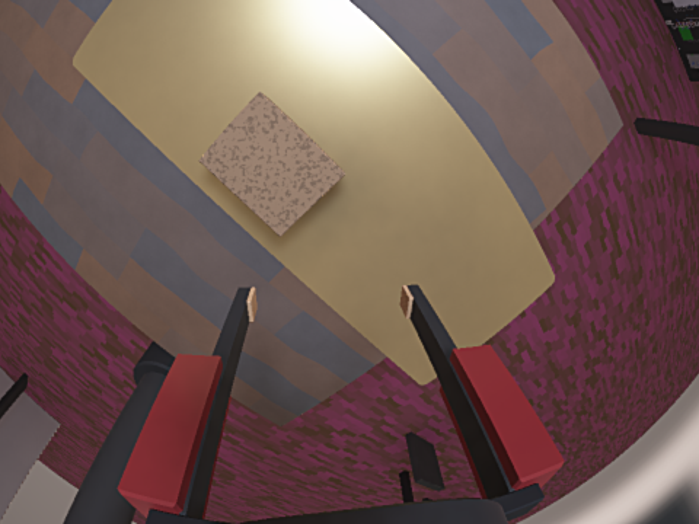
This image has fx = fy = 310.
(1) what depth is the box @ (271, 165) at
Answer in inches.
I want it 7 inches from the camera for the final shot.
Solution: 9
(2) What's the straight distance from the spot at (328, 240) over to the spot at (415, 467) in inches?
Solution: 53
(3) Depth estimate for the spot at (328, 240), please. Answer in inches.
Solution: 11
